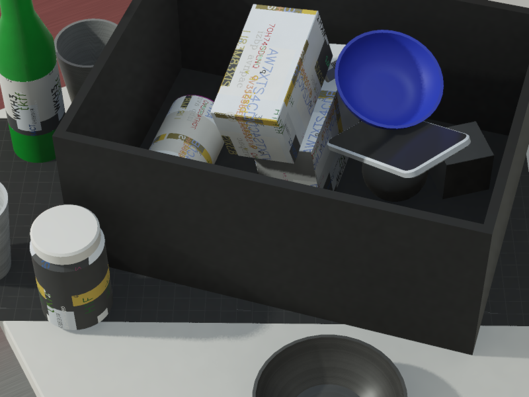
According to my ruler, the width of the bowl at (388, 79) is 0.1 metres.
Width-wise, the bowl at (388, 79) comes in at 0.1 metres.
